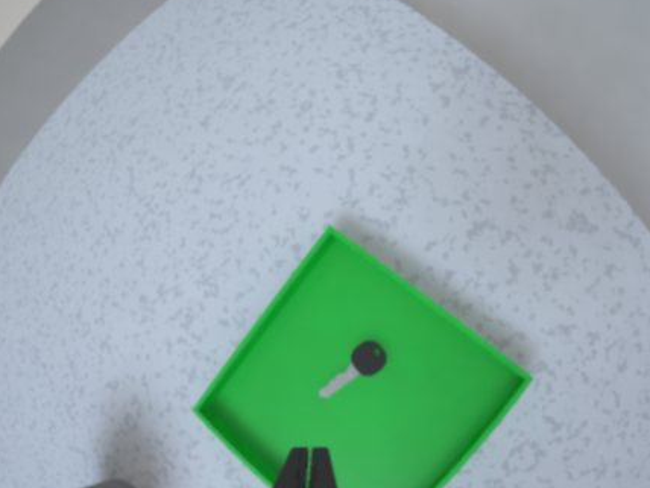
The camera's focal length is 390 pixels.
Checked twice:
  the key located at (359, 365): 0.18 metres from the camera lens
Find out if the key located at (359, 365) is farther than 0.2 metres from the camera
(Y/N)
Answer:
N
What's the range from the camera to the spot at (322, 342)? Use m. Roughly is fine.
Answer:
The distance from the camera to the spot at (322, 342) is 0.19 metres.
